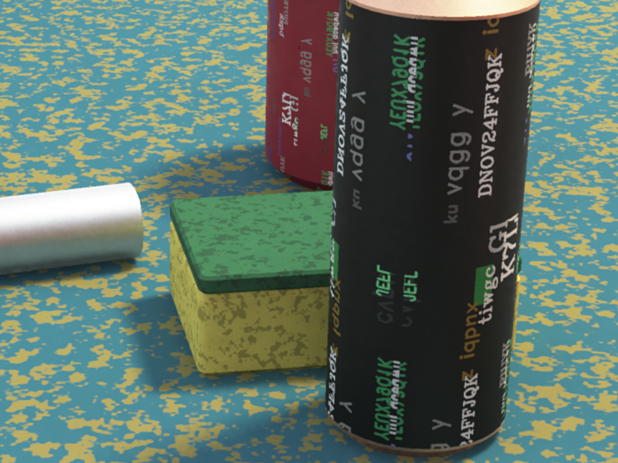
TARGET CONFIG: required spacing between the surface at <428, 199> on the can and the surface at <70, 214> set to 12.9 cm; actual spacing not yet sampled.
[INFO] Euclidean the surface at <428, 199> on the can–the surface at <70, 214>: 17.8 cm
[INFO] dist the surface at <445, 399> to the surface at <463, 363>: 1.2 cm
